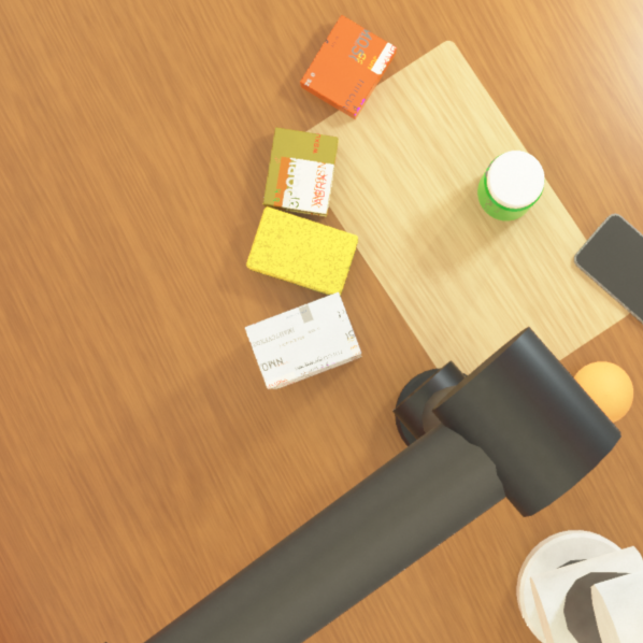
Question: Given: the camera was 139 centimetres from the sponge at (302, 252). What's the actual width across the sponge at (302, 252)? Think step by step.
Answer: Distance from the camera = 139.0 cm, as given
Opposite edges: (292, 283), (312, 222)
Apparent size = sqrt((312 - 292)**2 + (283 - 222)**2) = 64 px
Focal length ~ 1370 px
Actual size = distance from the camera * apparent size / focal length = 139.0 * 64 / 1370 = 6.5 cm
